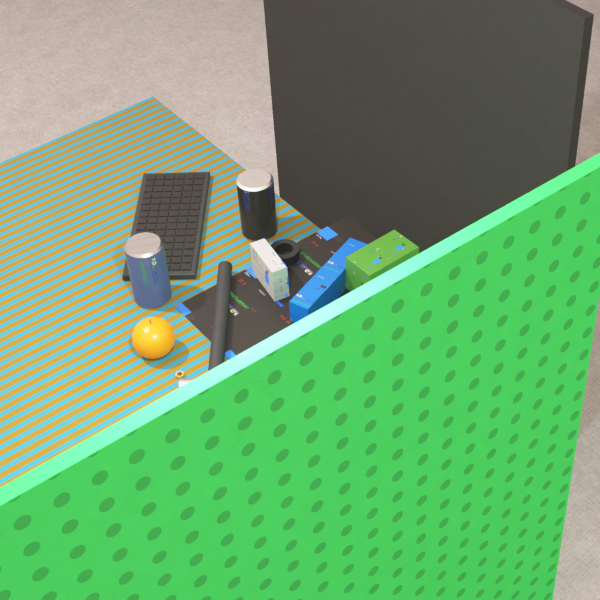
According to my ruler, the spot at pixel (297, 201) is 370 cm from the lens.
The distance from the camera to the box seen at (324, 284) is 256 cm.
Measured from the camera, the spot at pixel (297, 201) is 370 cm away.
